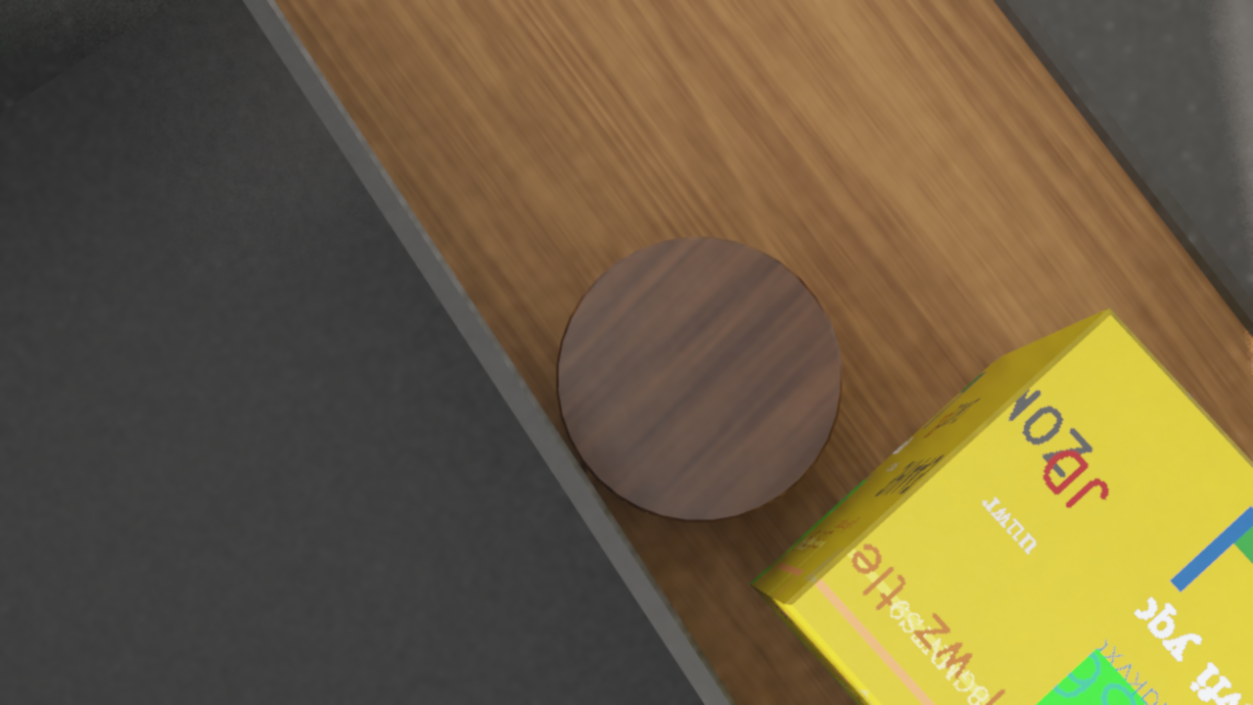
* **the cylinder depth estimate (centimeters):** 35
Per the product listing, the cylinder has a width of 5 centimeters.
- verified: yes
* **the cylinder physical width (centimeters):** 5
